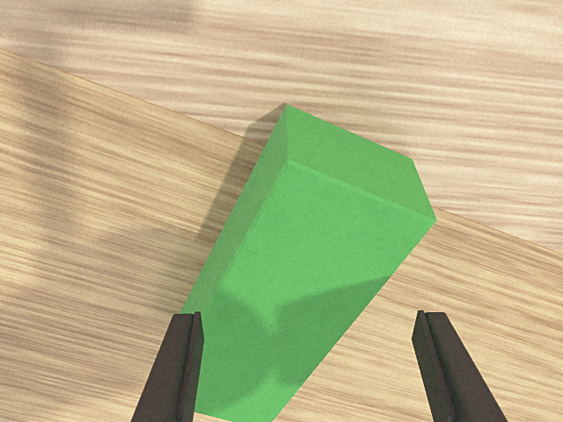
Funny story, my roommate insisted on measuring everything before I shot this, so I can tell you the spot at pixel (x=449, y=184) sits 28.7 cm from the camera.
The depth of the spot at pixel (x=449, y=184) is 28.7 cm.
